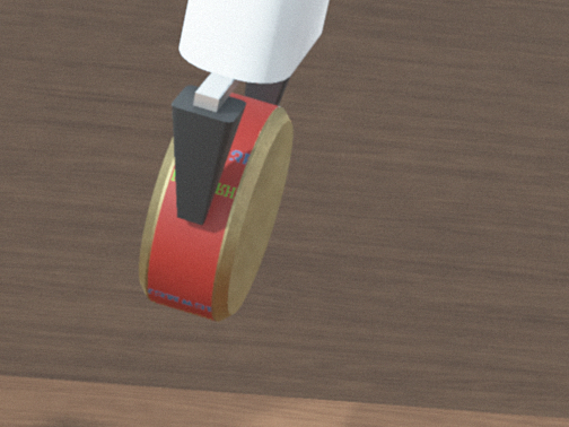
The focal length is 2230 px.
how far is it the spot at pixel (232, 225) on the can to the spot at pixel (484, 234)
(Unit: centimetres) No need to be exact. 239 cm.
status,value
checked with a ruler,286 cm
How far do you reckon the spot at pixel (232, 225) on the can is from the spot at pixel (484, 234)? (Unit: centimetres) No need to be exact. 286 cm.
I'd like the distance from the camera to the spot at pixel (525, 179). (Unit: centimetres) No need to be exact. 404 cm.
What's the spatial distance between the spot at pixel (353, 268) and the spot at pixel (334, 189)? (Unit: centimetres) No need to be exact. 29 cm.
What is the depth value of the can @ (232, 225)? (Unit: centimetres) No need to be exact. 97 cm.
